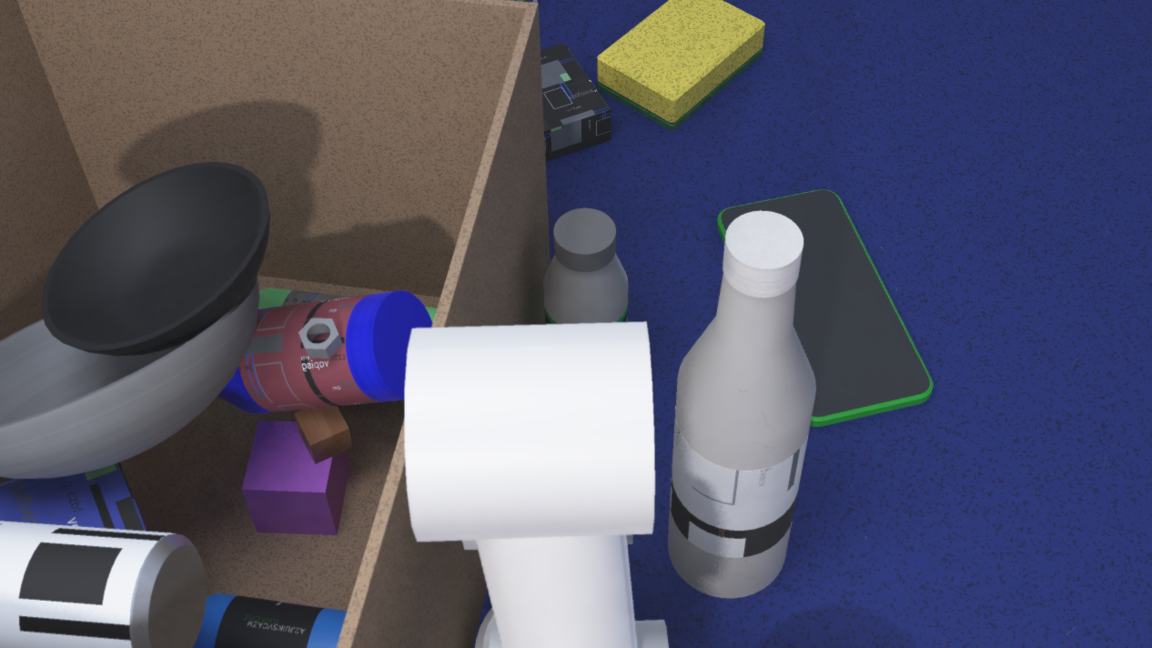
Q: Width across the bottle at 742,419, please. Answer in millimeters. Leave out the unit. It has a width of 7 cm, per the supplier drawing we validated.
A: 70
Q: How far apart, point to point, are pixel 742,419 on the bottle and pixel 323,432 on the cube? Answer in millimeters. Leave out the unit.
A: 262
